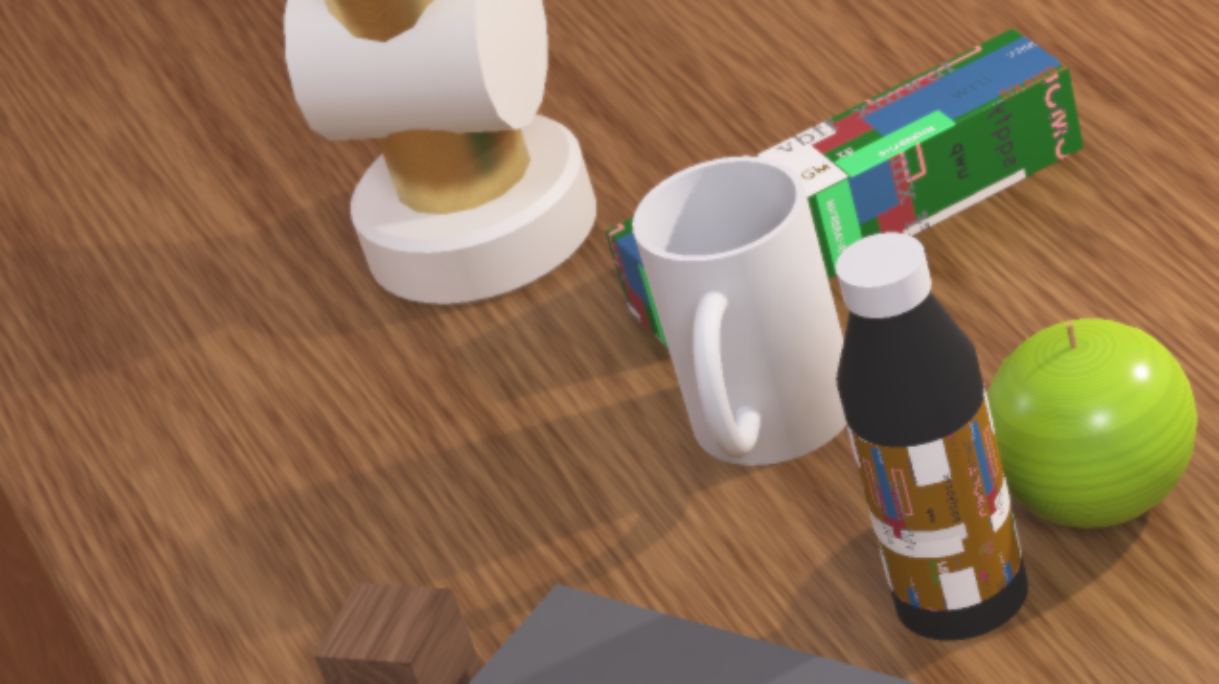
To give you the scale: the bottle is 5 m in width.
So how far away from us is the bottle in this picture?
113 cm

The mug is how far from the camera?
124 cm

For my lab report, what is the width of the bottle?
5 m can't be right. It looks like about 5 cm.

